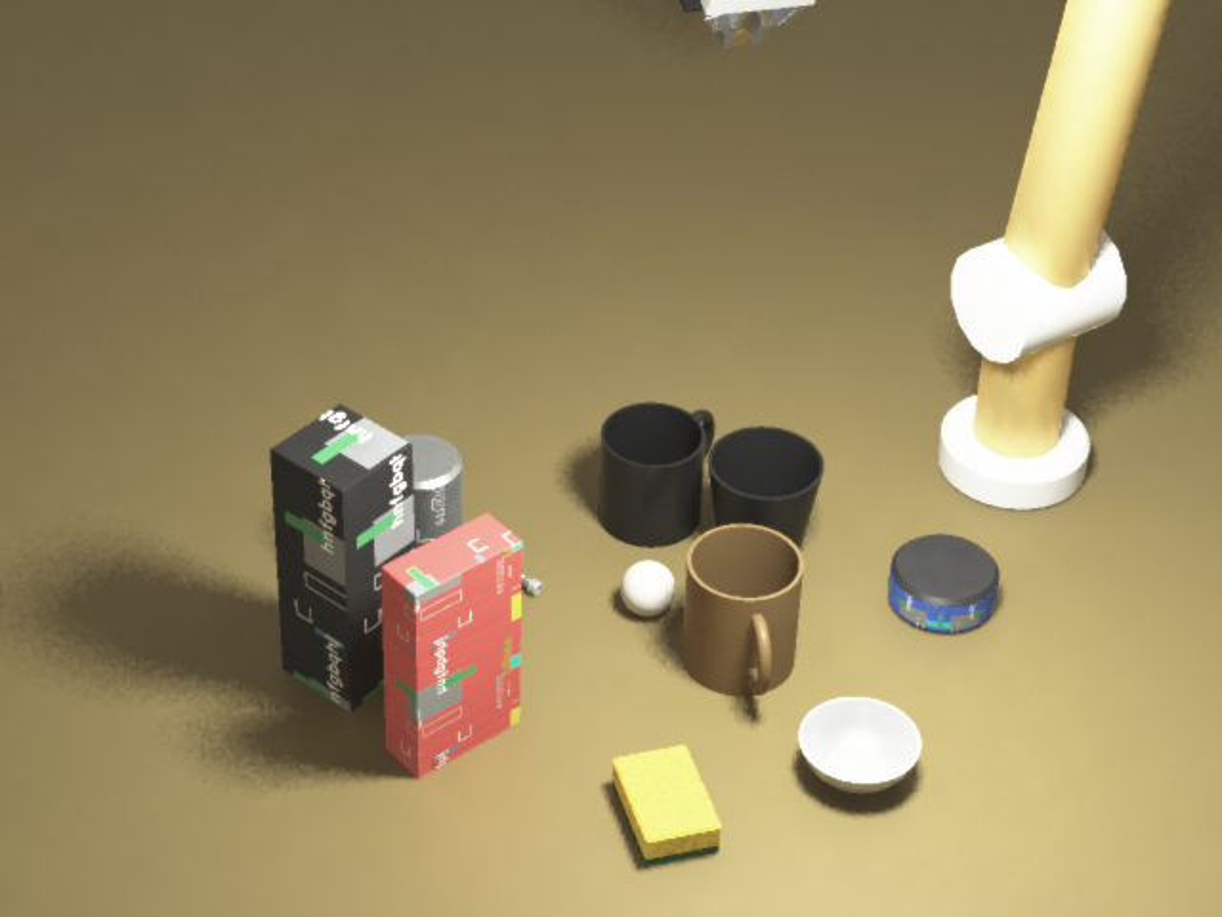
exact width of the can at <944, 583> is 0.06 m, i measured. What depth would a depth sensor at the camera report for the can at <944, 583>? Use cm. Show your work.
True span ≈ 6.0 cm (your figure)
Opposite edges: (888, 583), (997, 583)
Span in pixels = 997 - 888 = 109 px
Focal length ≈ 2840 px
Distance = focal length × true span / span in pixels = 2840 × 6.0 / 109 = 156.3 cm
